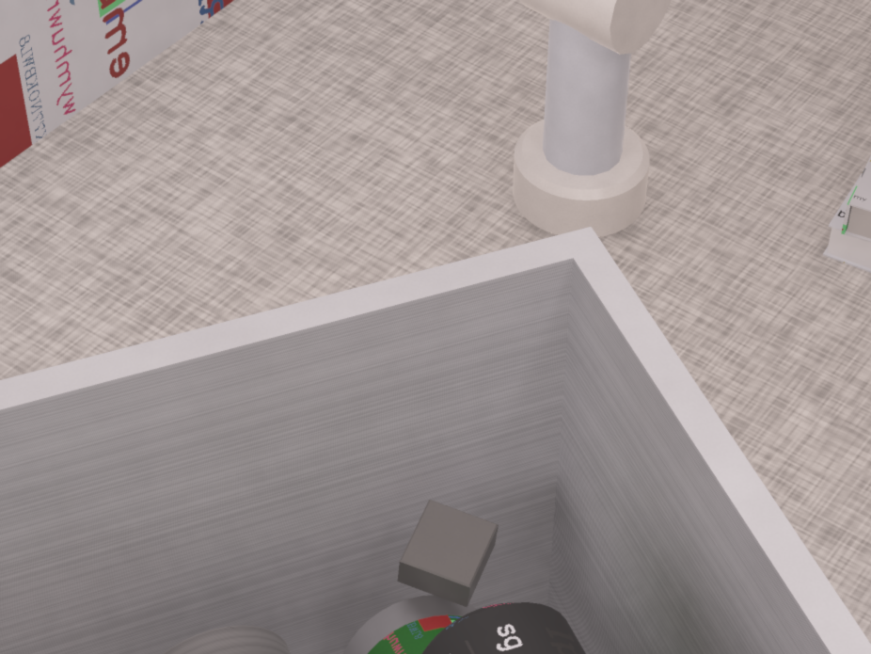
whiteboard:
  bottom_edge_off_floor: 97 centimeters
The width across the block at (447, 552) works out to 3 centimeters.
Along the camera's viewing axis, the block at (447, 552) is 79 centimeters out.
